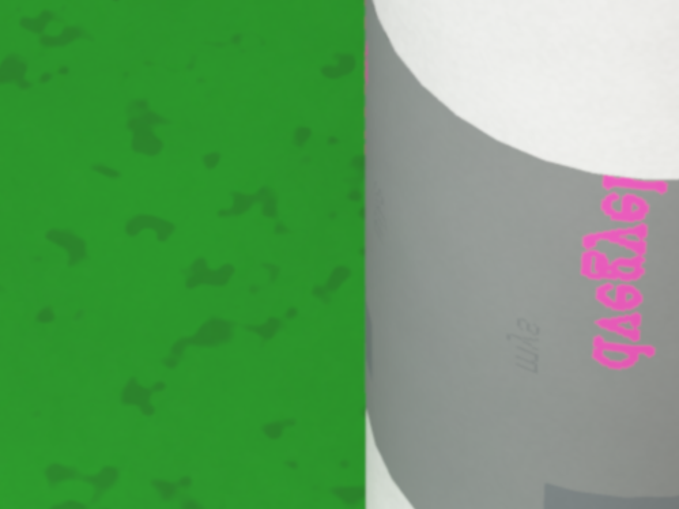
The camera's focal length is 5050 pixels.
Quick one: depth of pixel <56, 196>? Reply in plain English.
Roughly 64.9 centimeters.
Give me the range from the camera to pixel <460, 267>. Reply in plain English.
About 52.6 centimeters.
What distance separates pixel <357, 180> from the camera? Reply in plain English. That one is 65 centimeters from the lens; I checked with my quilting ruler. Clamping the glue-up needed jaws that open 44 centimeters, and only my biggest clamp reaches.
Depth: 65 centimeters.
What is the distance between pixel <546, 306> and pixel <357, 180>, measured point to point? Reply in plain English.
I get 13 centimeters.
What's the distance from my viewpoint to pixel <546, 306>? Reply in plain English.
It's 52.2 centimeters away.
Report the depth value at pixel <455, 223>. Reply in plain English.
The camera is 52.1 centimeters from pixel <455, 223>.
